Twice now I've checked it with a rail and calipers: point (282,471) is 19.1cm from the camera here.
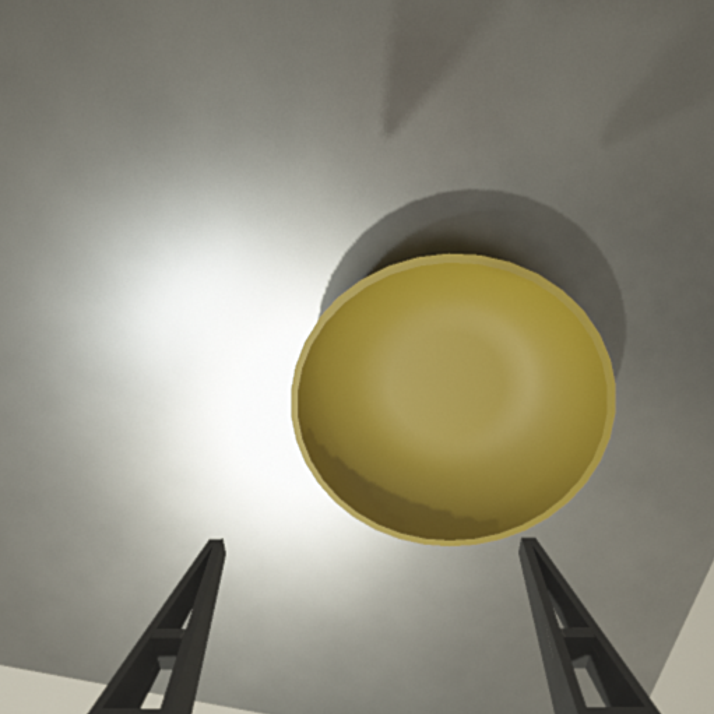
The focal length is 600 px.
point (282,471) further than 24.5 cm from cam No
